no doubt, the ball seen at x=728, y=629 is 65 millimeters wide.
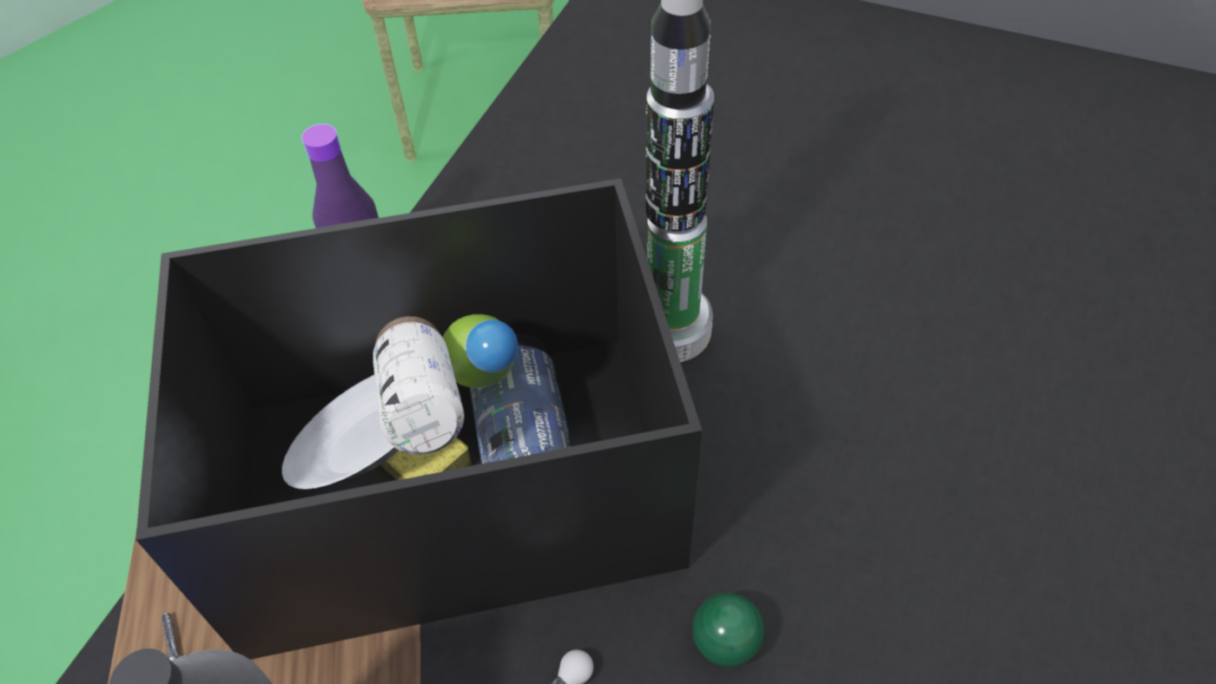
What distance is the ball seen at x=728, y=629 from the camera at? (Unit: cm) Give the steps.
Physical size ≈ 6.5 cm (your figure)
Edge pixels: (692, 629), (763, 629)
Size in the image = 763 - 692 = 71 px
Focal length ≈ 990 px
Depth = focal length · physical size / size in the image = 990 · 6.5 / 71 = 90.6 cm
